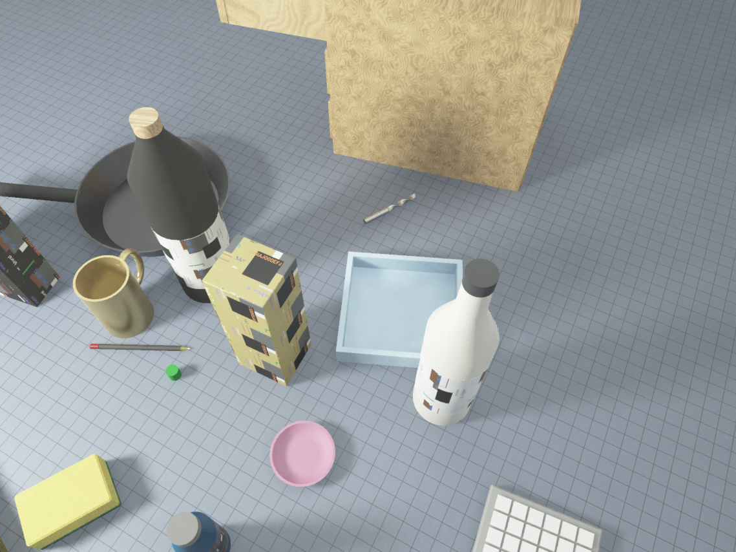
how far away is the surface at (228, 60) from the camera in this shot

112.2cm

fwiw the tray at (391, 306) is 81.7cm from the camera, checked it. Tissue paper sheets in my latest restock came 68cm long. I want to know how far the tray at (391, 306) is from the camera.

81.7cm

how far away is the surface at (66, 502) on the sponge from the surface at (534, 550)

53.1cm

